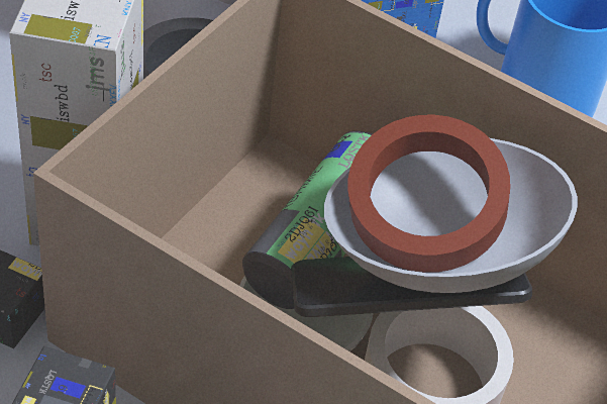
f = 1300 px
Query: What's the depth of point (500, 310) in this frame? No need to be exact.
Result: 95 centimetres
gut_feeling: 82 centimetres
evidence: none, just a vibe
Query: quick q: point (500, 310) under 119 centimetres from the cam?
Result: Yes
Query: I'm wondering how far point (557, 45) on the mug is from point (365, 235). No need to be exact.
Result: 29 centimetres
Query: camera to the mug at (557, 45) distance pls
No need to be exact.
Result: 101 centimetres
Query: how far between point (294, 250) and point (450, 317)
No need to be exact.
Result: 12 centimetres
